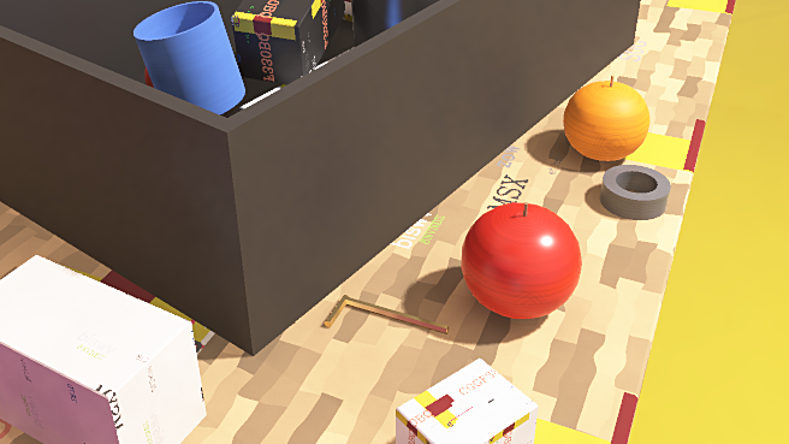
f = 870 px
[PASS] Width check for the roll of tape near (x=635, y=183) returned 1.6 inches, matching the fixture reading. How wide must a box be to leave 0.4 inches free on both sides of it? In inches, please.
2.4 inches

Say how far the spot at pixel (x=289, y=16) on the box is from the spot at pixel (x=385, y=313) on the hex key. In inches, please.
9.6 inches

